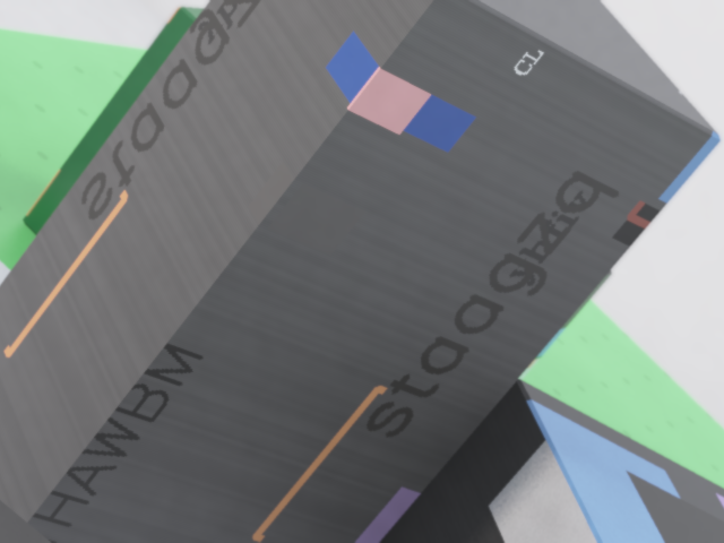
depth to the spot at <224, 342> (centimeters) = 46.5
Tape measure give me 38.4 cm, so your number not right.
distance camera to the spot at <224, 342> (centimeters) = 38.4
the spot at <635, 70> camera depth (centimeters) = 39.8
